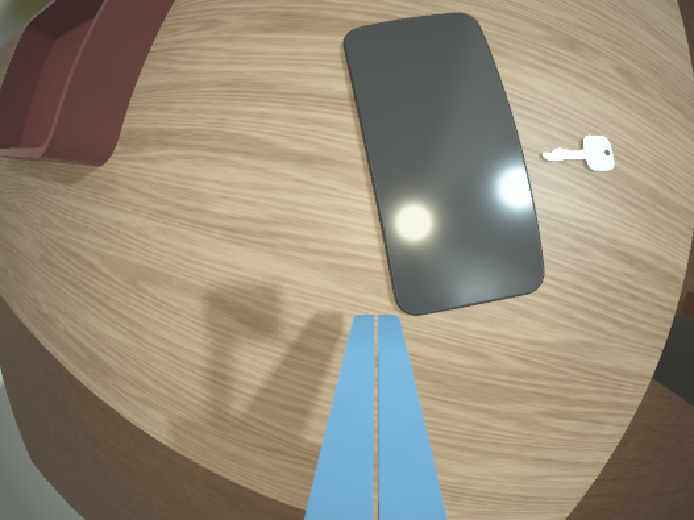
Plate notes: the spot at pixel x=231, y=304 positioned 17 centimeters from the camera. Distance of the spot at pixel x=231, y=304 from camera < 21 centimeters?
yes

